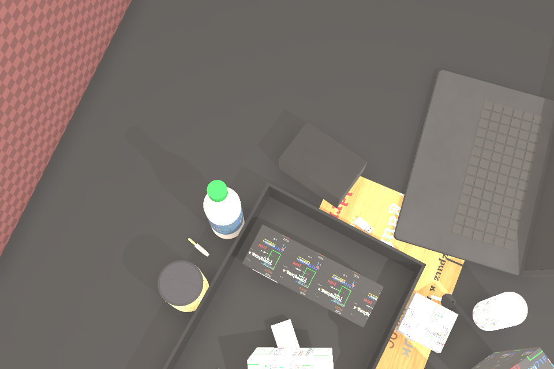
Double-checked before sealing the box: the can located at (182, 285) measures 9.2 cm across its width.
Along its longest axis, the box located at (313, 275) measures 25.9 cm.
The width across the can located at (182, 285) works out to 9.2 cm.
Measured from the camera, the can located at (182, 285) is 133.3 cm away.
